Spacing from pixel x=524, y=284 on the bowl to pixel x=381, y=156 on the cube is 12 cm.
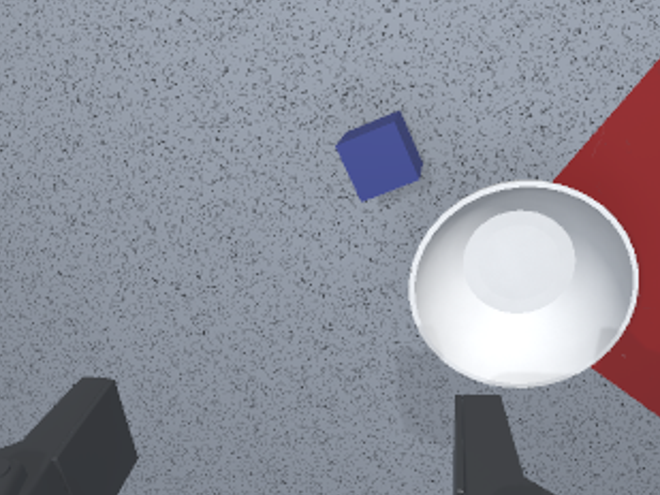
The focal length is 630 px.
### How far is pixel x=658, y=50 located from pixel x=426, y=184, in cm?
15.1 cm

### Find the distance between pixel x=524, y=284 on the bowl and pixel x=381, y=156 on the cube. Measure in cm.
12 cm

